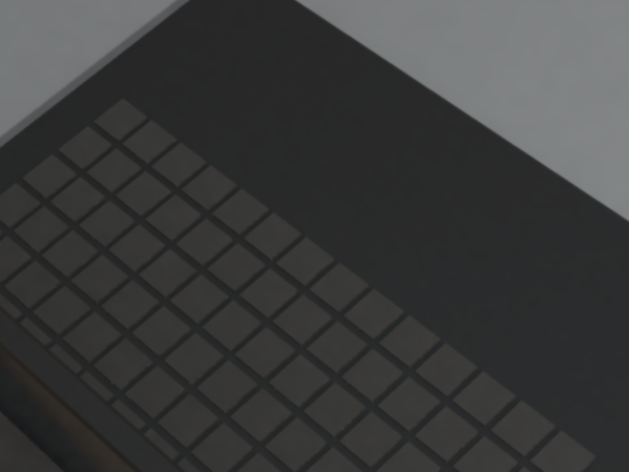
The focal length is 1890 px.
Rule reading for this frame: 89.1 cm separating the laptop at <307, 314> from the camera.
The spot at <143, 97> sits 99.7 cm from the camera.
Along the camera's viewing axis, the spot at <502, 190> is 91.5 cm out.
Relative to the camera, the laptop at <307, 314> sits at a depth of 89.1 cm.
